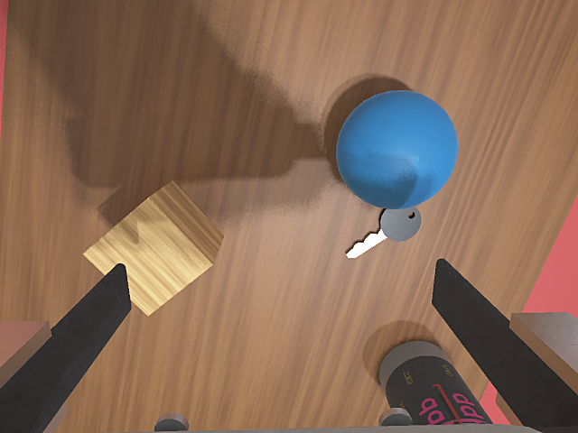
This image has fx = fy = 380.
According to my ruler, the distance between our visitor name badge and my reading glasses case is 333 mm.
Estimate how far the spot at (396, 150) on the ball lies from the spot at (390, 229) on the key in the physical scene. about 72 mm
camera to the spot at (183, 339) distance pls about 233 mm
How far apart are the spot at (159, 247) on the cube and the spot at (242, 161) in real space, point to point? about 64 mm
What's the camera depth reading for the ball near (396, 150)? about 152 mm
